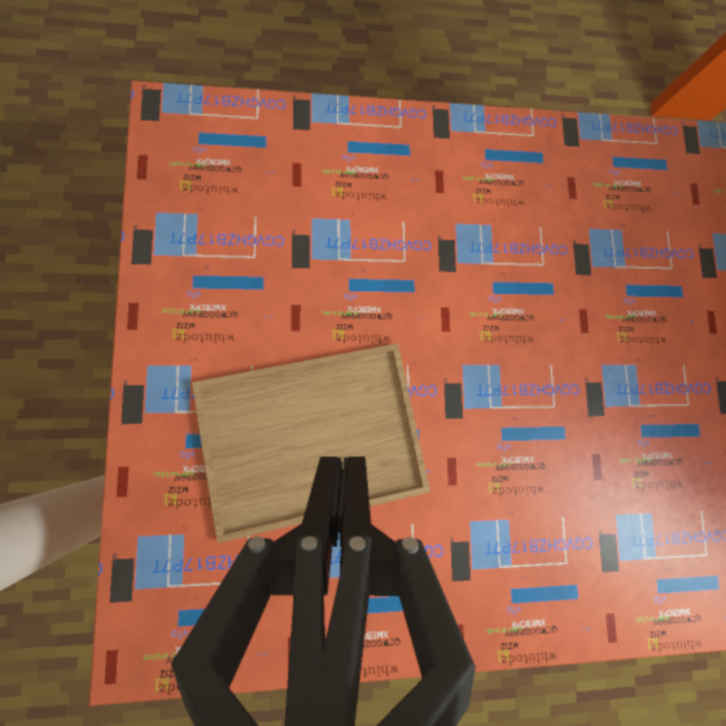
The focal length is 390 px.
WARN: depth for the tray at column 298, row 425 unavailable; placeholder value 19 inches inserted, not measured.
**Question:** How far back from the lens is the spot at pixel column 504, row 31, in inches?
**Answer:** Seen from the camera, the spot at pixel column 504, row 31 lies at a depth of 49.8 inches.

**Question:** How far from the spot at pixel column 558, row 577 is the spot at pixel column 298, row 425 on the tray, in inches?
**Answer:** A string stretched from the spot at pixel column 298, row 425 on the tray to the spot at pixel column 558, row 577 would measure 13.1 inches.

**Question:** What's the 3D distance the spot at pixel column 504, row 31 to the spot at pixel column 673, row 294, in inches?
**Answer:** From the spot at pixel column 504, row 31 to the spot at pixel column 673, row 294 it is 49 inches.

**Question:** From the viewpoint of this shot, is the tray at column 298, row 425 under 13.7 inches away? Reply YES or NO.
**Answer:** NO.

